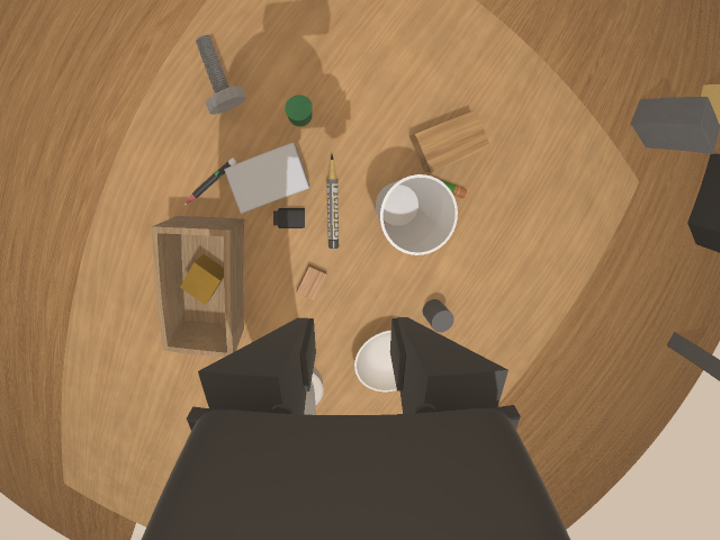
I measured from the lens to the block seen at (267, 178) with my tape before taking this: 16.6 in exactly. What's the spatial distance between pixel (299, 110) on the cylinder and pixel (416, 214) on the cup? It comes to 9.9 in.
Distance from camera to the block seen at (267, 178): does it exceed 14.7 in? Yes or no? Yes.
